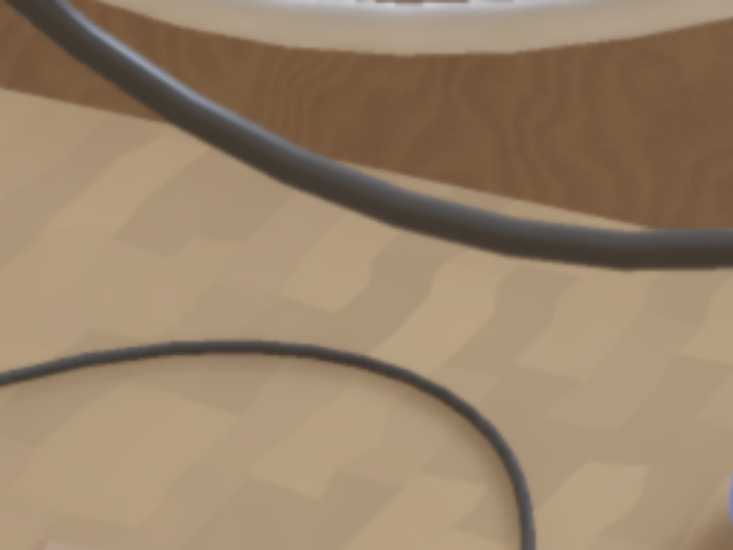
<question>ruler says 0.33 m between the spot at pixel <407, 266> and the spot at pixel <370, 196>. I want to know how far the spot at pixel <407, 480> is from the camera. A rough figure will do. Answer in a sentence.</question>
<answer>The distance from the camera to the spot at pixel <407, 480> is 0.93 m.</answer>
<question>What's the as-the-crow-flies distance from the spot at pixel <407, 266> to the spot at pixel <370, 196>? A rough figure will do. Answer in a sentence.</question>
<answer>As the crow flies, the spot at pixel <407, 266> to the spot at pixel <370, 196> is 0.33 m.</answer>
